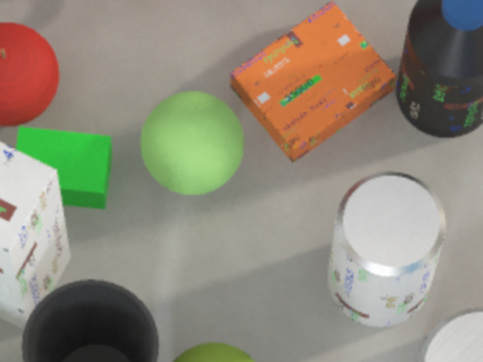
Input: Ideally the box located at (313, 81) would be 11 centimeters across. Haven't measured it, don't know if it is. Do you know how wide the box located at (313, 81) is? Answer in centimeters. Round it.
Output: 9 centimeters wide.
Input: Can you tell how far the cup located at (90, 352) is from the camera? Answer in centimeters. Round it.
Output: Roughly 166 centimeters from the viewpoint.
